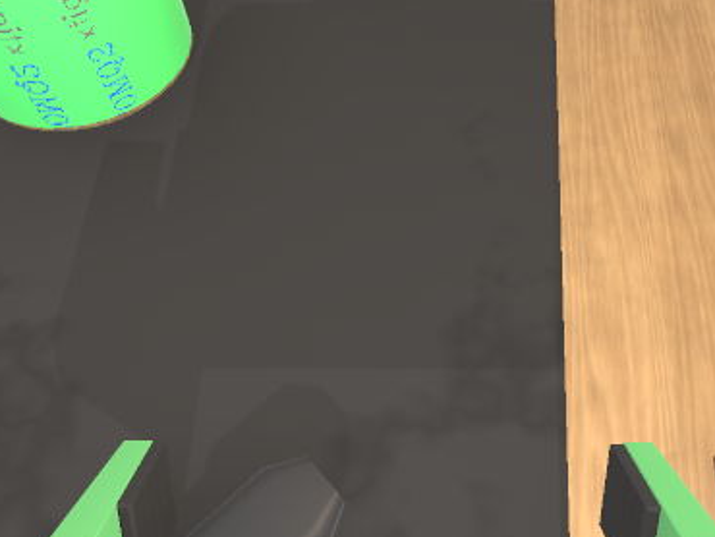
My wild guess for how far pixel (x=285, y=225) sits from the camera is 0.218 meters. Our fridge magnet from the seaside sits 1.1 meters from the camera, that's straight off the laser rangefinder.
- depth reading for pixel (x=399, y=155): 0.142 meters
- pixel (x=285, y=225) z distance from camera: 0.133 meters
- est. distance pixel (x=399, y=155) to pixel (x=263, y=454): 0.071 meters
